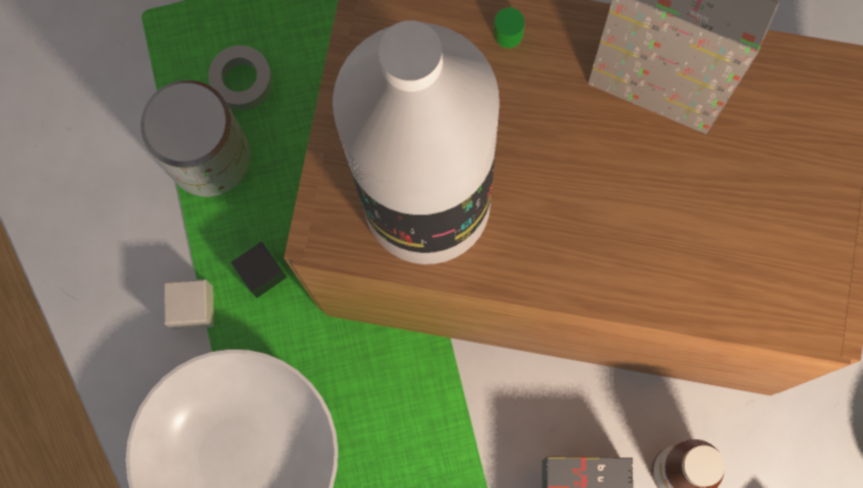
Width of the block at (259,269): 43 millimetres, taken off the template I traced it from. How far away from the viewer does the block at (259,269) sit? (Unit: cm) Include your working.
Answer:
Physical size = 4.3 cm (your figure)
Endpoints: (243, 280), (274, 259)
Size in the image = √((274 - 243)² + (280 - 259)²) = 37 px
Focal length ≈ 1350 px
Distance = focal length × physical size / size in the image = 1350 × 4.3 / 37 = 156.9 cm
